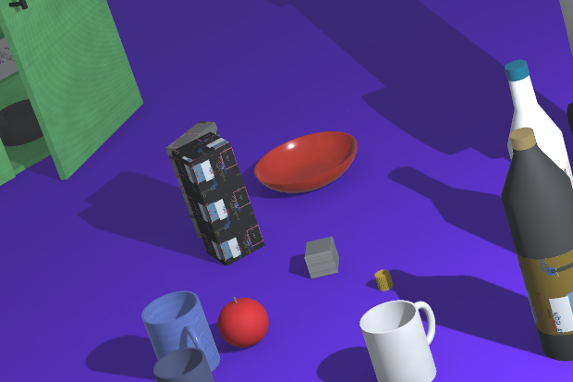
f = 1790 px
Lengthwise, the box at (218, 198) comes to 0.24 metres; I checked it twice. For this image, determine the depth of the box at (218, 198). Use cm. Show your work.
Physical size = 24.0 cm, as given
Endpoints: (197, 138), (240, 258)
Size in pixels = sqrt((240 - 197)**2 + (258 - 138)**2) = 127 px
Depth = focal length * physical size / size in pixels = 1790 * 24.0 / 127 = 338.3 cm
